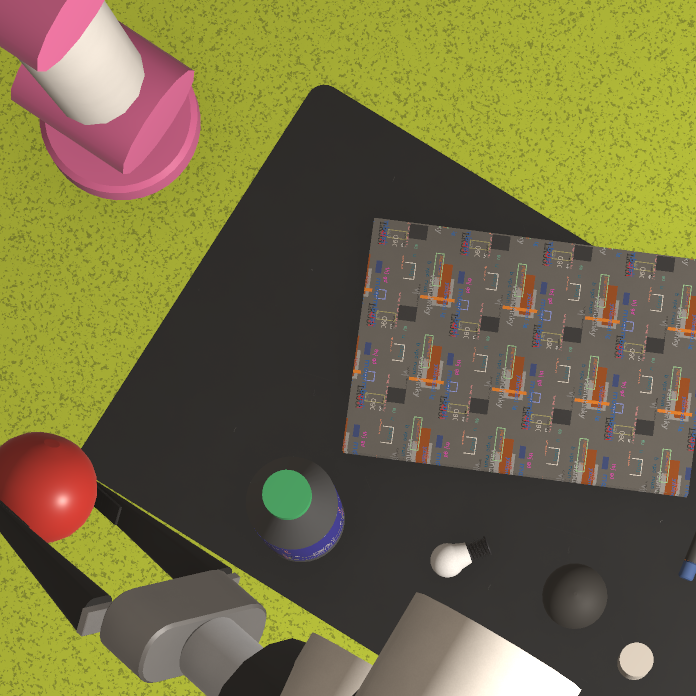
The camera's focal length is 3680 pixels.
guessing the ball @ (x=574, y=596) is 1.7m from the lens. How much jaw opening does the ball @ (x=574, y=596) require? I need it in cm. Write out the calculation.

Depth ≈ 239.5 cm
Endpoints: (542, 596), (606, 596)
Size in the image = 606 - 542 = 64 px
True size = depth * size in the image / focal length = 239.5 * 64 / 3680 = 4.2 cm
